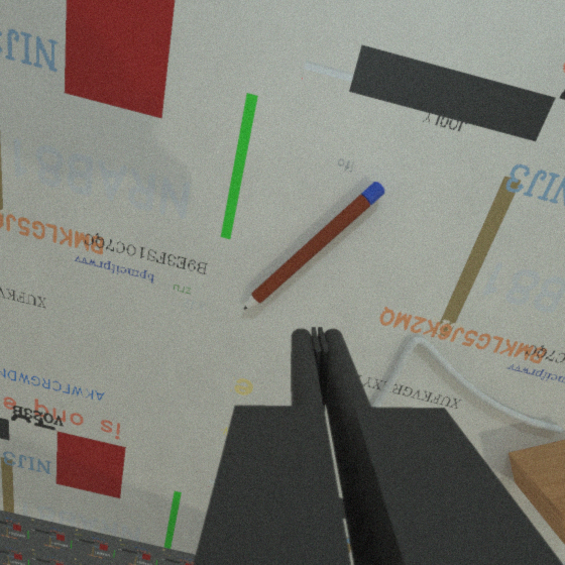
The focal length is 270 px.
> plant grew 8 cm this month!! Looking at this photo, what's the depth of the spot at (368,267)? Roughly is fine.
~19 cm
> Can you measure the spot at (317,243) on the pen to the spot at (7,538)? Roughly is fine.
~202 cm
